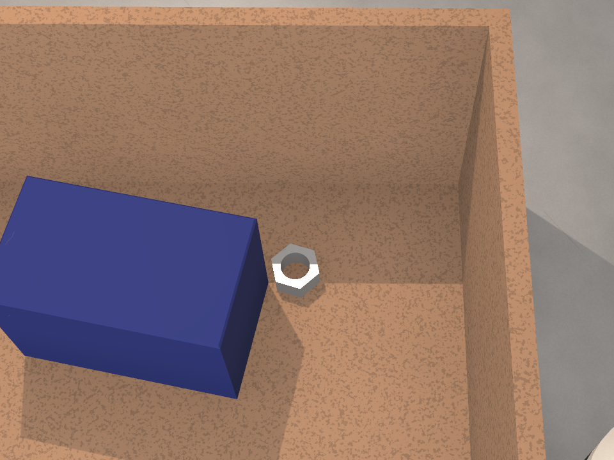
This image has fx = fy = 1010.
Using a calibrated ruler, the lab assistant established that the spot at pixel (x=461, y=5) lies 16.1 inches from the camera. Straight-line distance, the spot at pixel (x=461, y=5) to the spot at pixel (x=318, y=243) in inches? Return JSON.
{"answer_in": 4.8}

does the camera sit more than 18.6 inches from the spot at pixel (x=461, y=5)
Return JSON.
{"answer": false}

